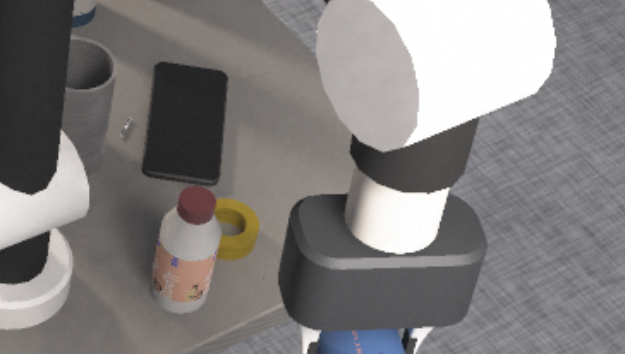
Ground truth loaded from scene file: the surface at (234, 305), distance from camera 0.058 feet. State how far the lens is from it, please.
About 4.8 feet, going by the photo. Is 0.058 feet a typo?

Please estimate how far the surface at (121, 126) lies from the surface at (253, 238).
~0.6 feet

